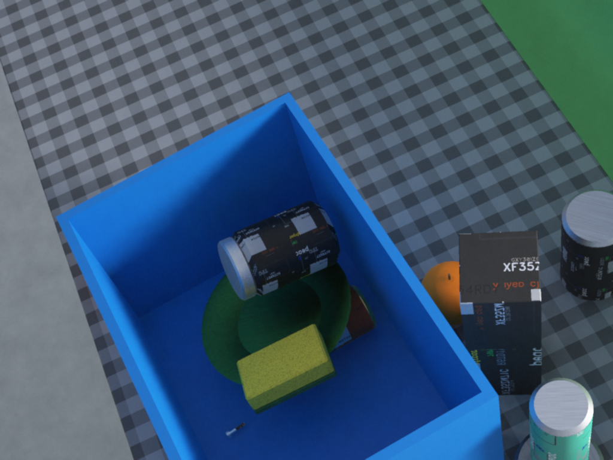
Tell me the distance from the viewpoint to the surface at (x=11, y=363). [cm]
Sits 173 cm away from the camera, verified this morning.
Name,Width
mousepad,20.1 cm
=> 173 cm
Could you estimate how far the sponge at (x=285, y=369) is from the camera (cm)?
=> 76.4 cm
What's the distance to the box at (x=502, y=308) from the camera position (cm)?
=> 69 cm
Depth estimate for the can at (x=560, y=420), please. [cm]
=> 66.7 cm
